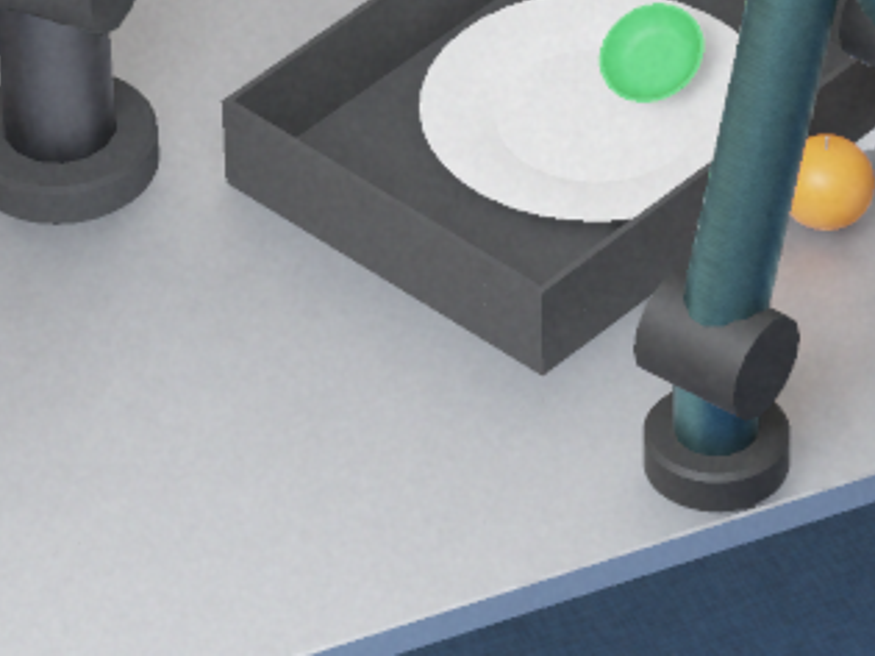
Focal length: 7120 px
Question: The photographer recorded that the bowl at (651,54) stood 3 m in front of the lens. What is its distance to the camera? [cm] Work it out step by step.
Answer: Distance from the camera: about 300.0 cm (as stated)
There's nothing to calculate: the depth is 300.0 cm.
